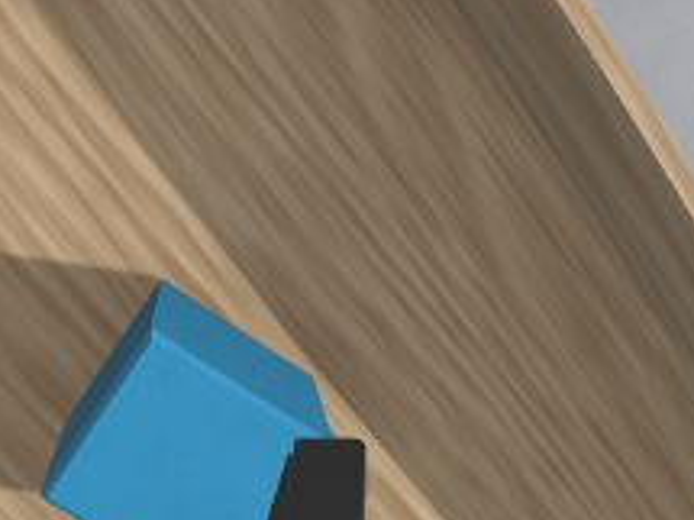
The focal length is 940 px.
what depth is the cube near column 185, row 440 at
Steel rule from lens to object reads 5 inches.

5 inches, as you mentioned.

